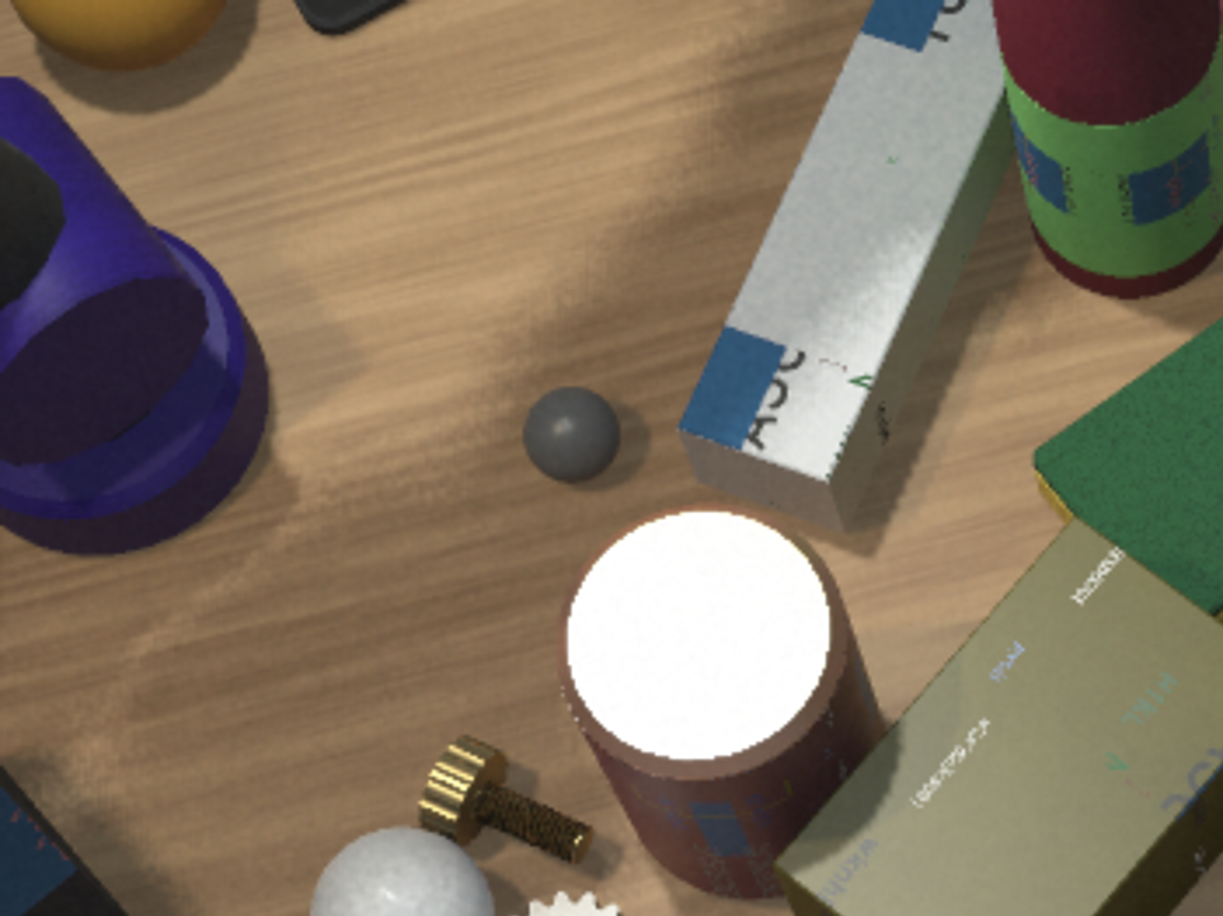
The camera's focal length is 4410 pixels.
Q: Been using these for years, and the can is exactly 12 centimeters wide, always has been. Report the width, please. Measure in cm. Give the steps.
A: True span = 12.0 cm (from the question)
No estimate is needed, so the answer is 12.0 cm.
